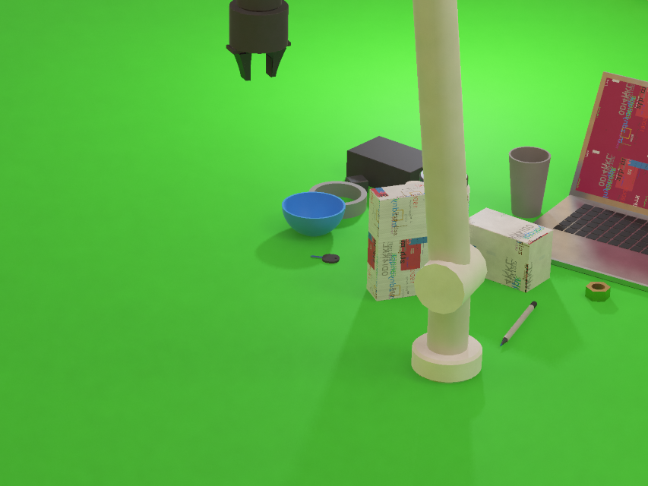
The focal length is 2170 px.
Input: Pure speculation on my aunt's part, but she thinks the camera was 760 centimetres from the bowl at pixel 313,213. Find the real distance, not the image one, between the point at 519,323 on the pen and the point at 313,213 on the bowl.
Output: approximately 46 centimetres
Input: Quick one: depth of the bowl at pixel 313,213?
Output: approximately 346 centimetres
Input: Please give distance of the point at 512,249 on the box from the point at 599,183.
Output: approximately 34 centimetres
